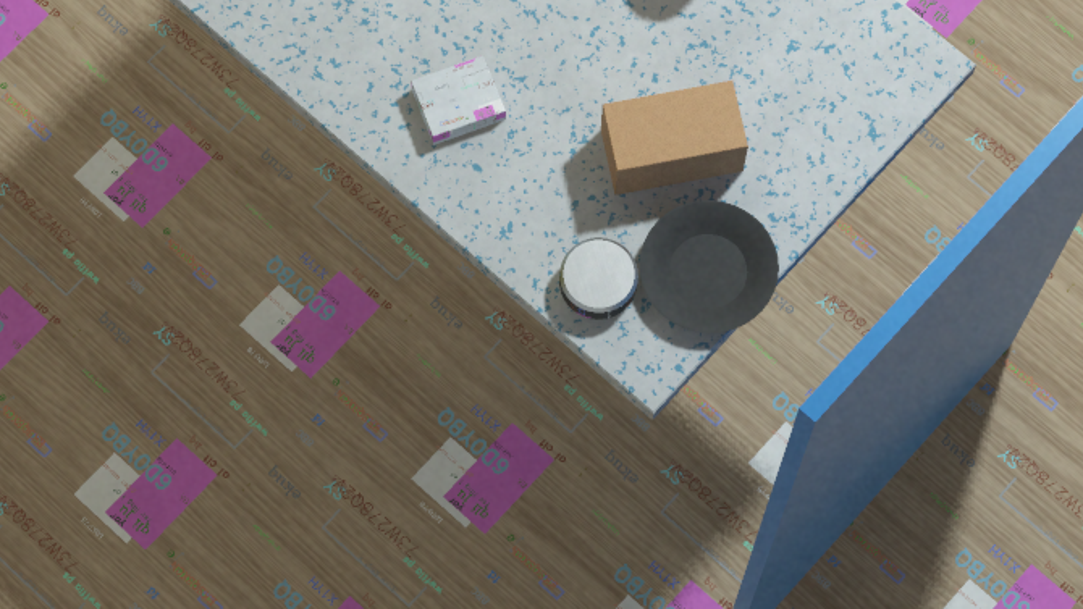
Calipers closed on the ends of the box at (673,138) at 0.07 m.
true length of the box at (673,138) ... 0.07 m
